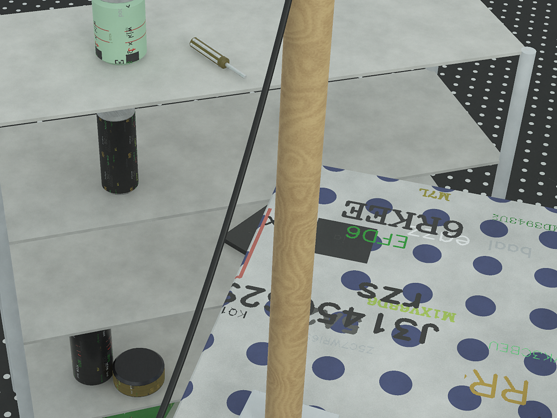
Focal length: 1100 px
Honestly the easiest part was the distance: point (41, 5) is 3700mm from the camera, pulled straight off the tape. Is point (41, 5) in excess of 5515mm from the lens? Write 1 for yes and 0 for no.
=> 0
